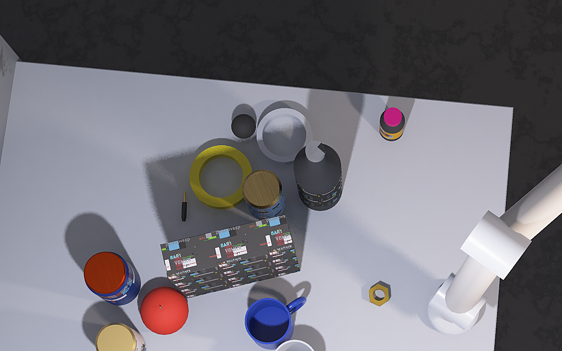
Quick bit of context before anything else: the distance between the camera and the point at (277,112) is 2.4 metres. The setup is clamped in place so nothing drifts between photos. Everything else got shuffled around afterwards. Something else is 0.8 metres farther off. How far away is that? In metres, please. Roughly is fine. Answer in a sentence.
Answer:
Going by the figure you gave, it's 3.2 metres.
